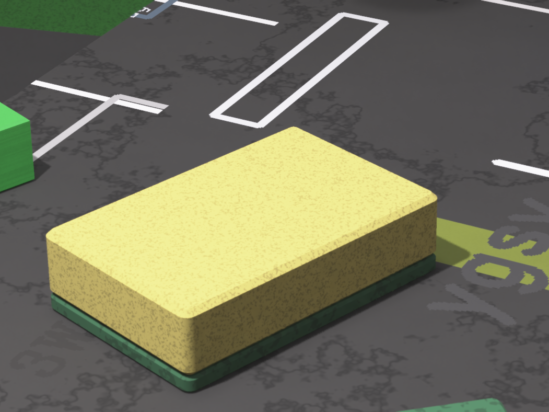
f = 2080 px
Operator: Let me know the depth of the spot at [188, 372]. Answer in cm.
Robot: 65.7
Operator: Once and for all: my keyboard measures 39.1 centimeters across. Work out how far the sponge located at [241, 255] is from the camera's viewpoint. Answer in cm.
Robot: 67.7
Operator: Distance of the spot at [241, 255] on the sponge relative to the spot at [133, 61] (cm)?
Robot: 22.4
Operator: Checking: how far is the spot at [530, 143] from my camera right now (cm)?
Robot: 81
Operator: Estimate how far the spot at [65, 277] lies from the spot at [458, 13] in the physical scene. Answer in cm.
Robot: 29.4
